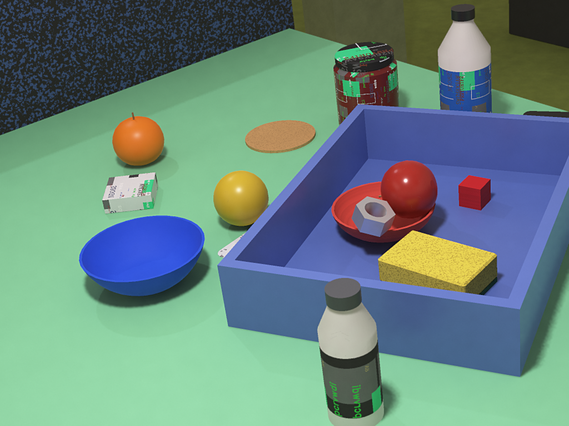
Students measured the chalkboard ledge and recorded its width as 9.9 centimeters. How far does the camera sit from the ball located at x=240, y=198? 115.7 centimeters
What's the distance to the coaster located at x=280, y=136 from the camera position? 140.5 centimeters
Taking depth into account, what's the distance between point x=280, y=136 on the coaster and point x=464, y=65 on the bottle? 29 centimeters
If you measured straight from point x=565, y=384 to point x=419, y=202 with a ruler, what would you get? 28.2 centimeters
